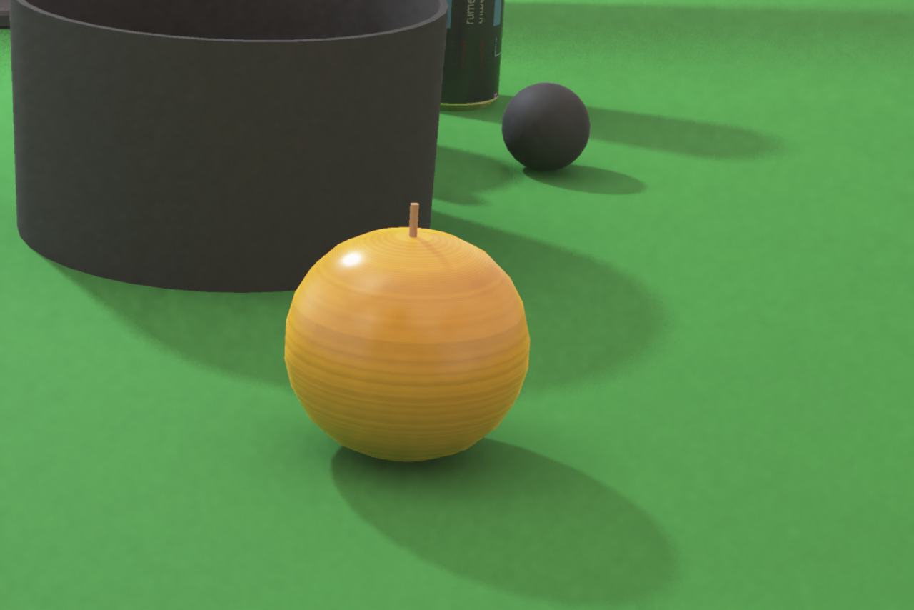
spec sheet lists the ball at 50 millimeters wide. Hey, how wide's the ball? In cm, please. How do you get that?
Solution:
Physical span = 5.0 cm (your figure)
No estimate is needed, so the answer is 5.0 cm.
